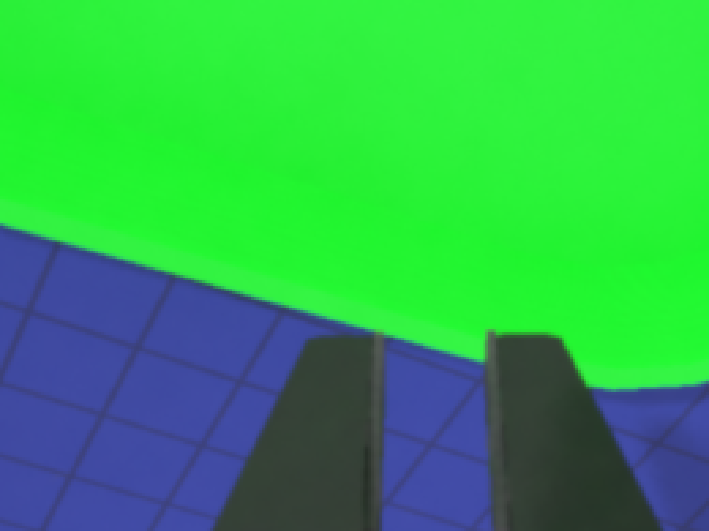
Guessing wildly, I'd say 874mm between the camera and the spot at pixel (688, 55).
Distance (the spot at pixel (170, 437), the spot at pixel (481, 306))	104mm.
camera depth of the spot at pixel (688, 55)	224mm.
